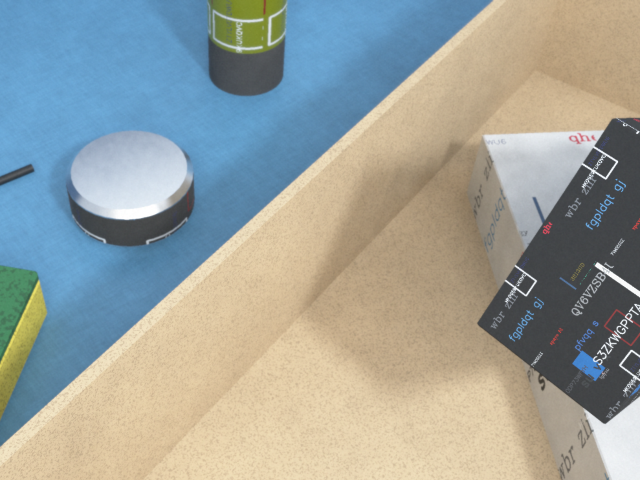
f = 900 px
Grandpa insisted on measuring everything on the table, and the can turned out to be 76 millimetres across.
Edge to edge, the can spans 76 millimetres.
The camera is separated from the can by 544 millimetres.
